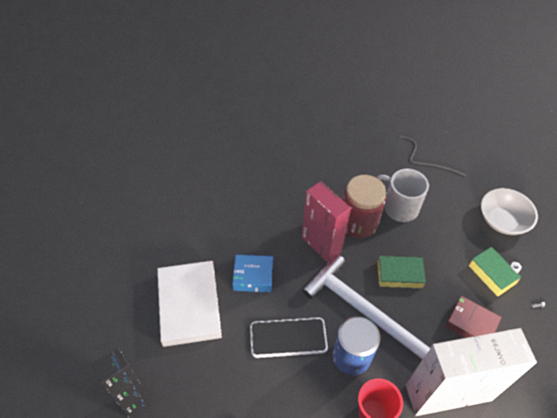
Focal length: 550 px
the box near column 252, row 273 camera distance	1129 mm
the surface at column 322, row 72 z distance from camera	1530 mm
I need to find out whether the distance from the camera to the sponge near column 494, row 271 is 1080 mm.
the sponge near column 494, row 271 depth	1142 mm
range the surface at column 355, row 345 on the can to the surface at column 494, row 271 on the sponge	380 mm
